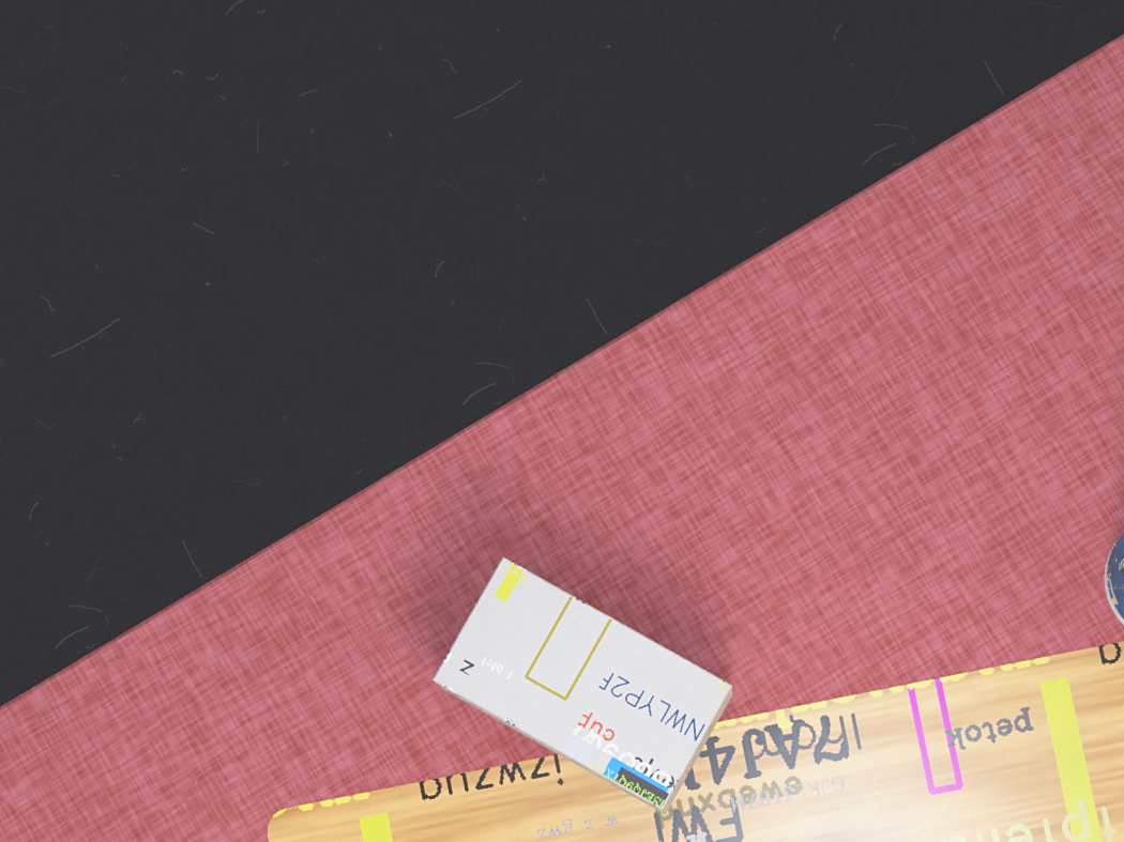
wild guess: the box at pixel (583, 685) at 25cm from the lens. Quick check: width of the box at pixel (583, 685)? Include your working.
Depth ~ 179.8 cm
Endpoints: (548, 748), (619, 622)
Size in pixels = sqrt((619 - 548)**2 + (748 - 622)**2) = 145 px
Focal length ~ 3700 px
Physical size = depth * size in pixels / focal length = 179.8 * 145 / 3700 = 7.0 cm
